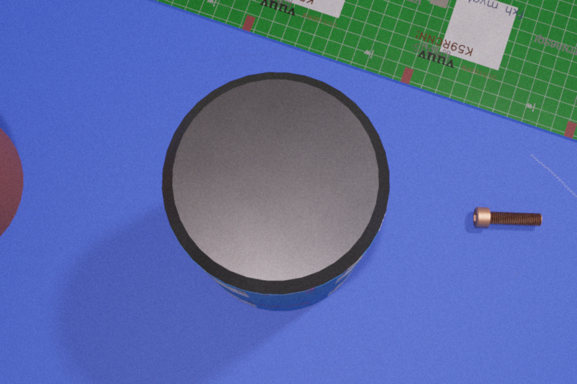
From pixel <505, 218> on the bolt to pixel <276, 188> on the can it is 14.3 cm.
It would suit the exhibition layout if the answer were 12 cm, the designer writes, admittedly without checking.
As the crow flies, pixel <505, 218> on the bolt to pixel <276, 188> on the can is 14.3 cm.
